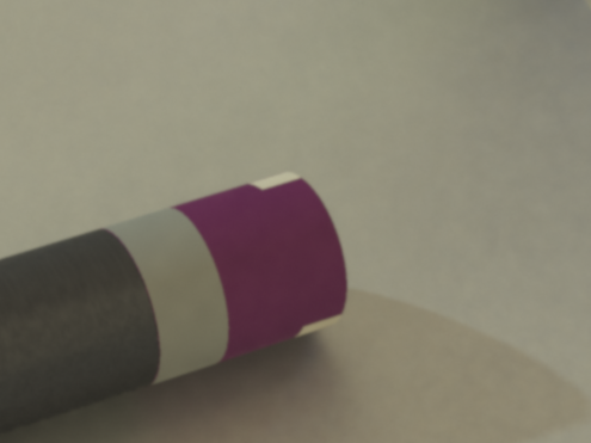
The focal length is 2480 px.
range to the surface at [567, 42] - 0.38 m
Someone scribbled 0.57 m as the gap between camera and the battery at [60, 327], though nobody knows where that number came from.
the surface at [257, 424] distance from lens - 0.32 m
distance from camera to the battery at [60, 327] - 0.3 m
